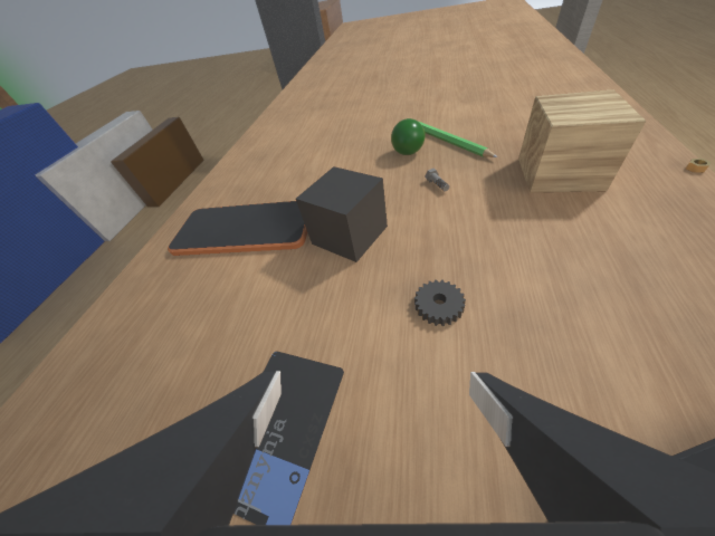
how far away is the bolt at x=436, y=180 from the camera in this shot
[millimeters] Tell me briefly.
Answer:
I'd say 304 mm.
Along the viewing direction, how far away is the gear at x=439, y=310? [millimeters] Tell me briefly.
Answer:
Approximately 202 mm.
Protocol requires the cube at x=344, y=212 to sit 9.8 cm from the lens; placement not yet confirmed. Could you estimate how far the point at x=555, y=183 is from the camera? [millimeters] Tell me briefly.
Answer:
The depth is 270 mm.
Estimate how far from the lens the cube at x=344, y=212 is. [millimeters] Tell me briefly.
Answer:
I'd estimate 219 mm.
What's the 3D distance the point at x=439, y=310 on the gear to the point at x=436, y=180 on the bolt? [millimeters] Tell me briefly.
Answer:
roughly 158 mm
